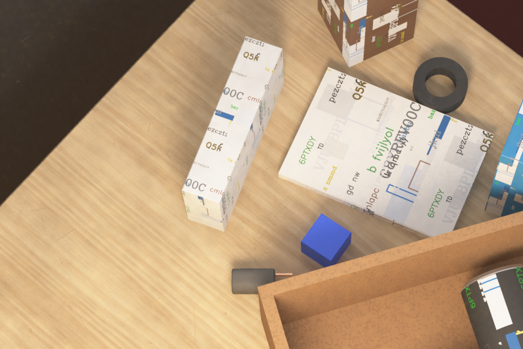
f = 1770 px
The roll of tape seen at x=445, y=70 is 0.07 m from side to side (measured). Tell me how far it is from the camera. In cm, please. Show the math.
Real size ≈ 7.0 cm (given)
Opposite edges: (415, 73), (465, 94)
Apparent size = √((465 − 415)² + (94 − 73)²) = 54 px
Distance = focal length × real size / apparent size = 1770 × 7.0 / 54 = 229.4 cm
